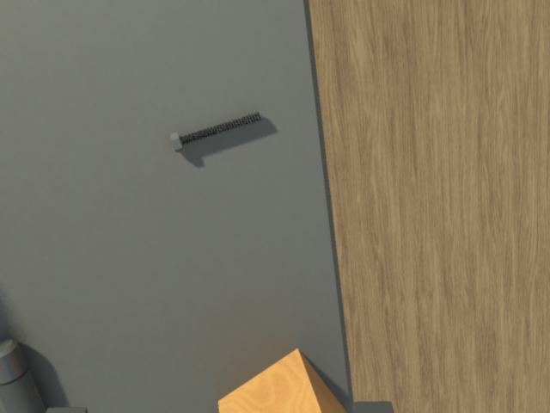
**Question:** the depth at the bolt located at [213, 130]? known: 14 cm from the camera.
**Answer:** According to the information above, 14 cm.

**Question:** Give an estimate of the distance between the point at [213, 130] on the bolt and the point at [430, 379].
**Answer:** 110.9 cm

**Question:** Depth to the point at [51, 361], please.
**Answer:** The camera is 15.6 cm from the point at [51, 361].

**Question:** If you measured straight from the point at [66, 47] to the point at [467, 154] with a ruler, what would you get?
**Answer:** I get 94 cm.

